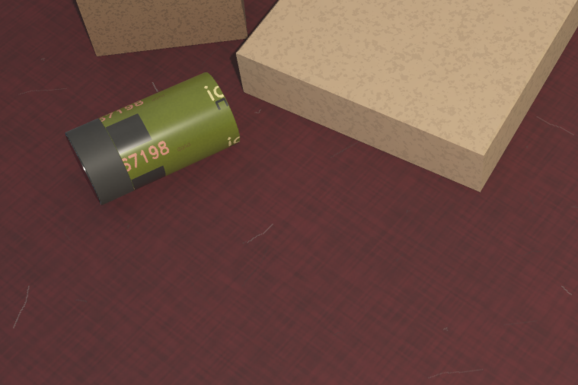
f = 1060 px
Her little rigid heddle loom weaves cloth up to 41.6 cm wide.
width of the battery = 2.5 cm
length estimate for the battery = 5 cm
